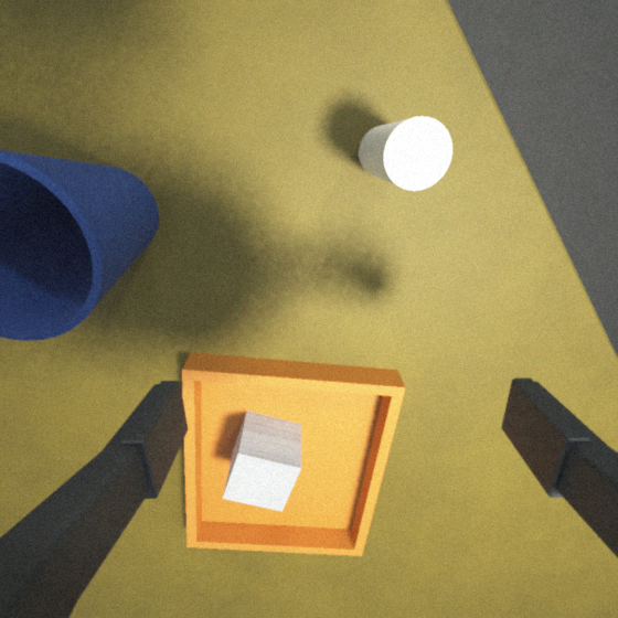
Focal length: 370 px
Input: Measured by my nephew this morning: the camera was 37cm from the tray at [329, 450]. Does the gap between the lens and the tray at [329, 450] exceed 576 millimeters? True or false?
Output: False
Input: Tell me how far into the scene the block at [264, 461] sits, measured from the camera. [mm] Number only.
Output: 303
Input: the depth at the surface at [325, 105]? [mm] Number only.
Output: 252
